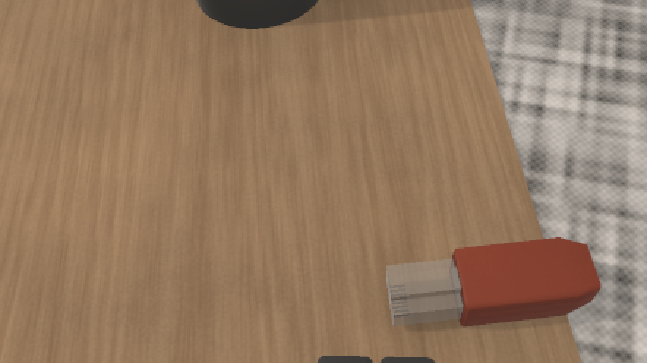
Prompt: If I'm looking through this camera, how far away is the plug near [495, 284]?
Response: ~0.125 m

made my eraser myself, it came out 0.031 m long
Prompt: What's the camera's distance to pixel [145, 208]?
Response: ~0.158 m

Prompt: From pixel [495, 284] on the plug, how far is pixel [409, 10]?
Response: ~0.1 m

